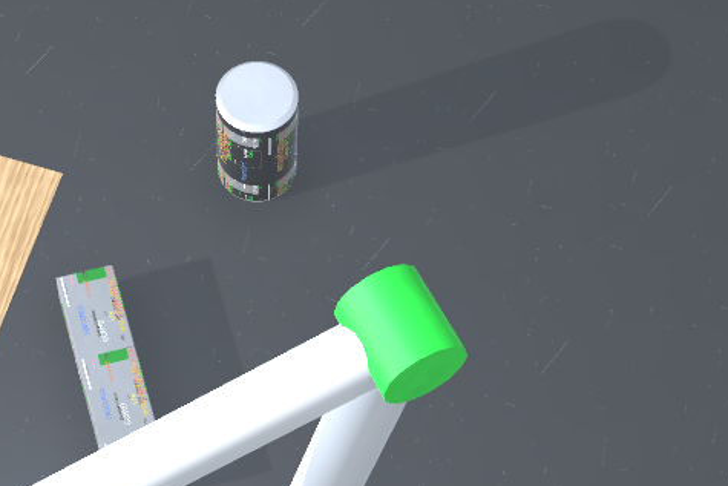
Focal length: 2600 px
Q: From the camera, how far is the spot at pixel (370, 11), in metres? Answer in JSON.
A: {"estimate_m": 2.26}
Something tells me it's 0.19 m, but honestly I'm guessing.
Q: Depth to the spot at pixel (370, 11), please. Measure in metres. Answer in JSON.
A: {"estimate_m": 2.26}
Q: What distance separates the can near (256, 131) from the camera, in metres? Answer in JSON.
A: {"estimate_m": 2.06}
